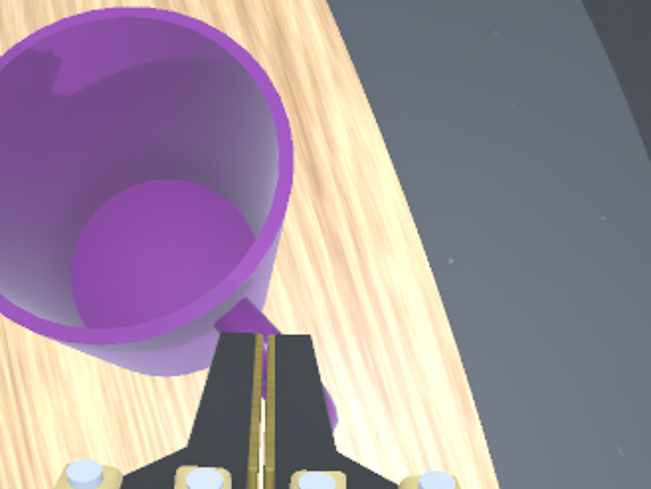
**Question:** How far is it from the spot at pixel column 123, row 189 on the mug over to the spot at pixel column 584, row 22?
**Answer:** 22.8 centimeters.

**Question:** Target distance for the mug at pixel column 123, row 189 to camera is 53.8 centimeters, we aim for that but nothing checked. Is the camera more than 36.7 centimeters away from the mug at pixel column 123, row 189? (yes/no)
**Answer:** No.

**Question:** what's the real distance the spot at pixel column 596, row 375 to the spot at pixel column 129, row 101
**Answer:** 19.7 centimeters.

